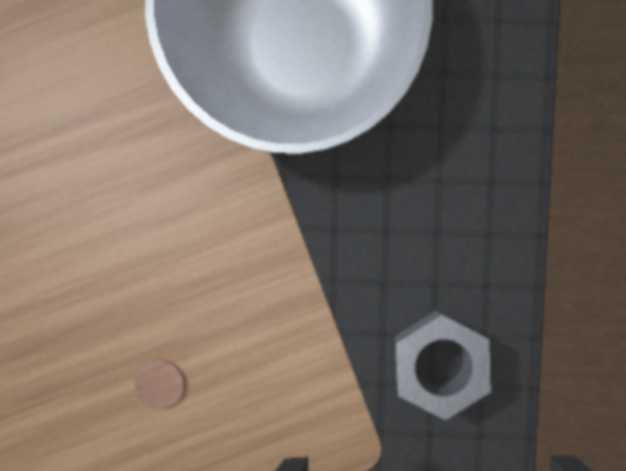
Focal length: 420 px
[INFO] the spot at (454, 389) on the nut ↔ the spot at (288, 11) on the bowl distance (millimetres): 179
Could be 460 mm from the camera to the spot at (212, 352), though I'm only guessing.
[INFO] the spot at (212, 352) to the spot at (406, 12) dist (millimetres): 167
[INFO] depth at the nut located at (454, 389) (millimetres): 164
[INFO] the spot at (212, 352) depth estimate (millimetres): 198
